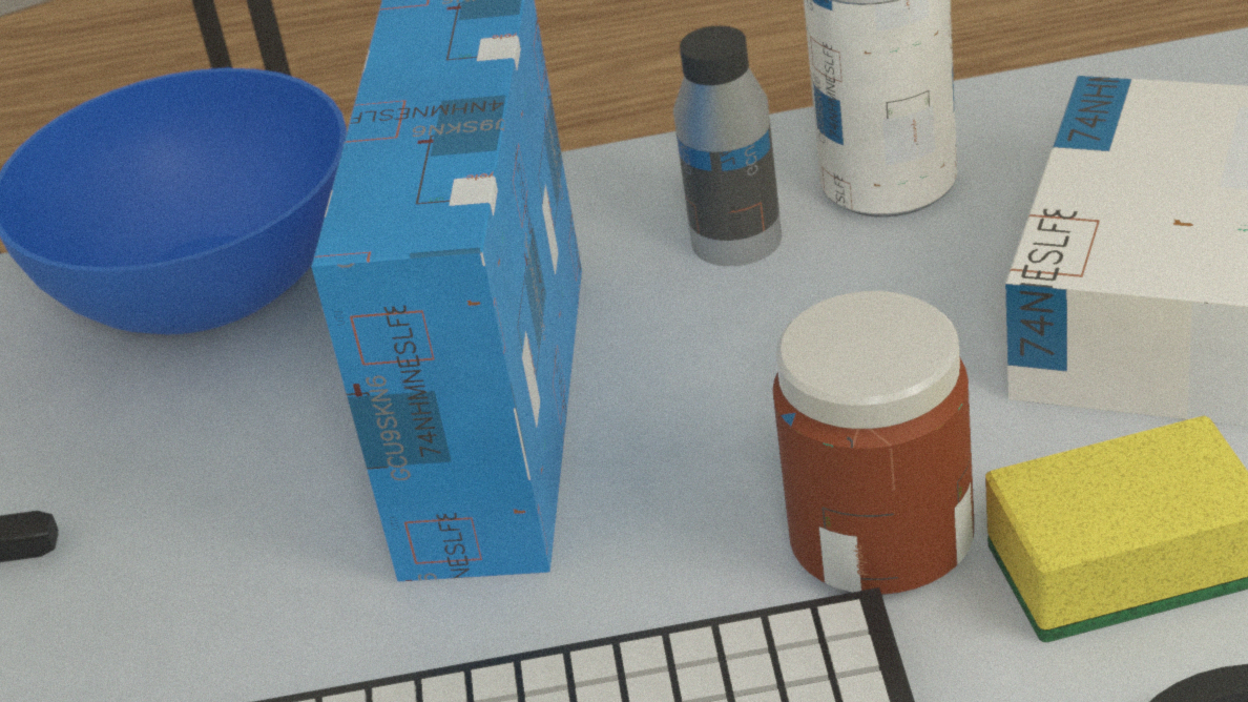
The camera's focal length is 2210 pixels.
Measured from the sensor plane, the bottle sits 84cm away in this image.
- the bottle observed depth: 84cm.
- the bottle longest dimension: 9.5cm.
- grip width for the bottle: 3.6cm.
